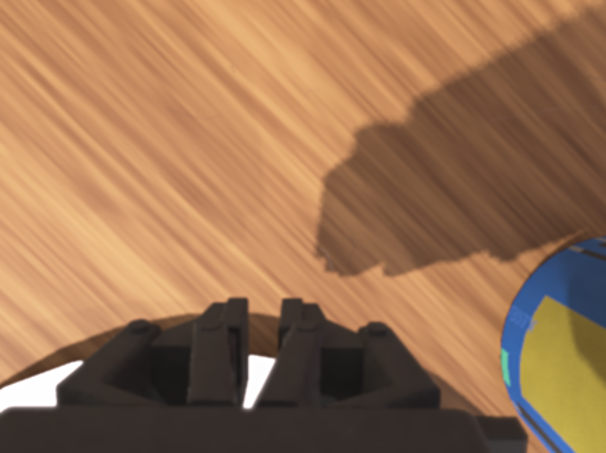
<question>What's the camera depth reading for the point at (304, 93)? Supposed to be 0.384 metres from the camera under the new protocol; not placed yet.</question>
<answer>Around 0.169 metres.</answer>
